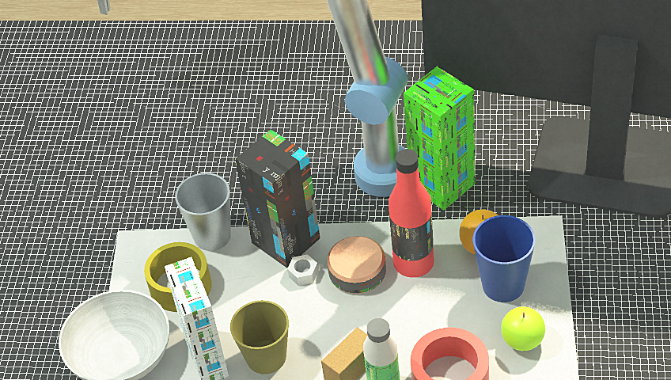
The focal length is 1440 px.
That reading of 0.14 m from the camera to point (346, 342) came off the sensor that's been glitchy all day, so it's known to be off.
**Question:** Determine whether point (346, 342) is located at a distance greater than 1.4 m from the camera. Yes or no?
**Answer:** Yes.

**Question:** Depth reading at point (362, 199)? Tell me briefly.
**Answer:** Approximately 2.21 m.

